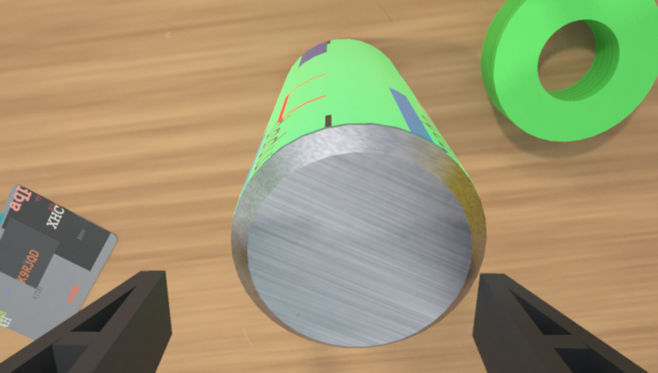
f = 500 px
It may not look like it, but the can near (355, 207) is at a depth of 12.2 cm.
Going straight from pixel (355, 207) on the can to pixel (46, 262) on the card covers 28.3 cm.
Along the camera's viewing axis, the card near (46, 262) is 32.6 cm out.
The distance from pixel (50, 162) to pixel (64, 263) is 7 cm.
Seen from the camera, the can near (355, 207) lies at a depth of 12.2 cm.
